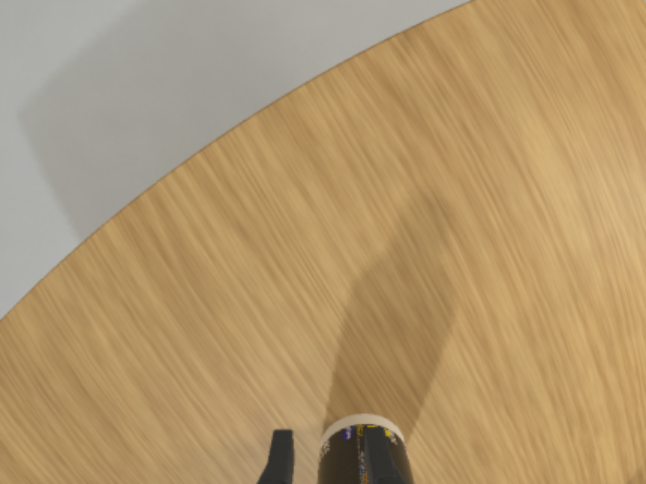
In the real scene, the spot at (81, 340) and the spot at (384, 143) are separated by 11 inches, point to point.
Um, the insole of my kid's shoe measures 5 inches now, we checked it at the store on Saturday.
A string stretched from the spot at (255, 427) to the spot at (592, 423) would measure 12 inches.
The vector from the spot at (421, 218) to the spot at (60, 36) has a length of 48 inches.
